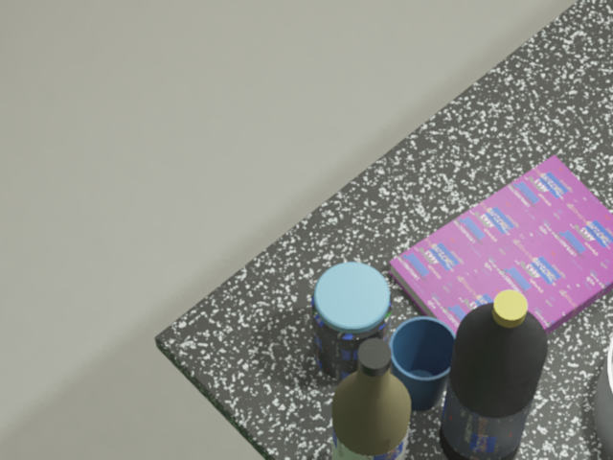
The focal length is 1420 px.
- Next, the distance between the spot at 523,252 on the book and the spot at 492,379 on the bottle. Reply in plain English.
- Looks like 0.34 m.
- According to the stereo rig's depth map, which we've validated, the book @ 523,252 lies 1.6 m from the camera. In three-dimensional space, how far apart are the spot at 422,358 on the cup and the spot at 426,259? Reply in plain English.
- 0.13 m
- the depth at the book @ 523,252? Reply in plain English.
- It's 1.6 m away.
